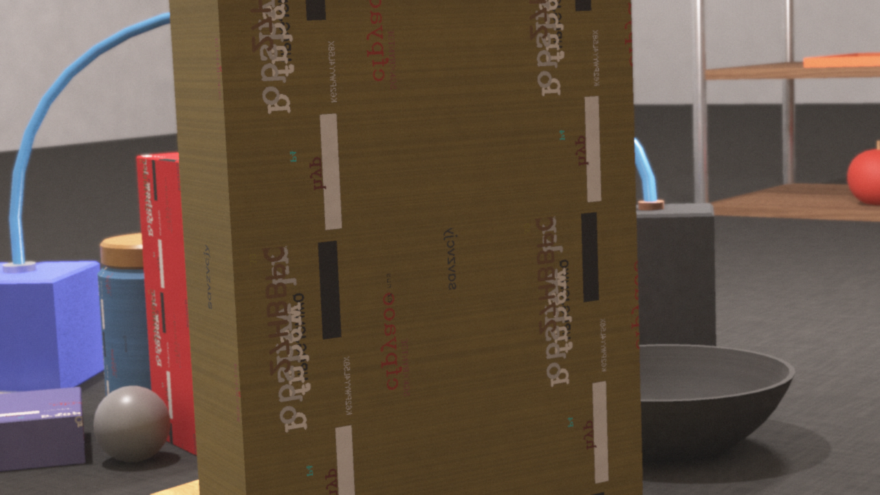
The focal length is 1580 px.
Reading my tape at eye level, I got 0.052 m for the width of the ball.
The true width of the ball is 0.052 m.
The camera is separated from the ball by 1.087 m.
